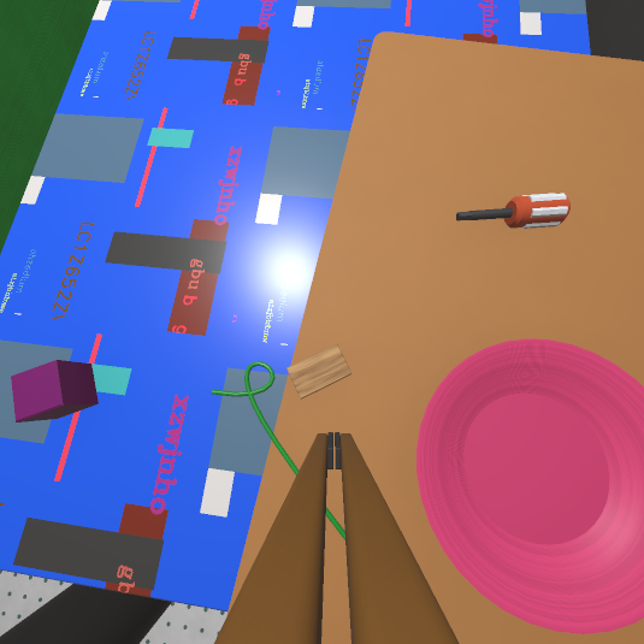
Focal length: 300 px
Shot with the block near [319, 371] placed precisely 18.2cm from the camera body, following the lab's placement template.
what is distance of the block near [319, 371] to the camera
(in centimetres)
18.2cm
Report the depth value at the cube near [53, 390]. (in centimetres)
roughly 17.1cm
